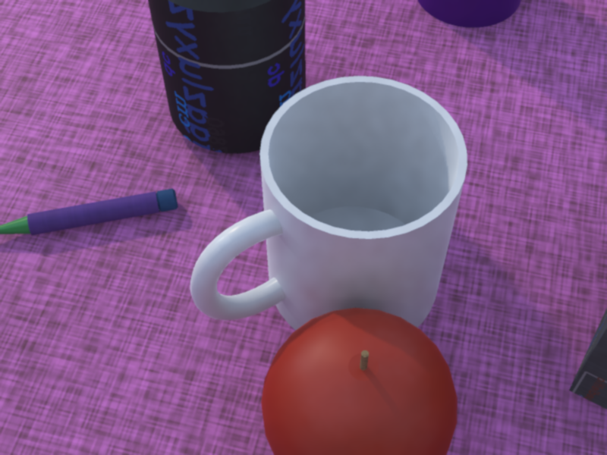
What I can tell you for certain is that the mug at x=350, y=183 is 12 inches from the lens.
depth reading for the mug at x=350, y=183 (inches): 12
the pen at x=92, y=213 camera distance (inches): 12.2
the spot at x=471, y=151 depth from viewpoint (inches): 13.1
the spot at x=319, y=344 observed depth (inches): 9.3
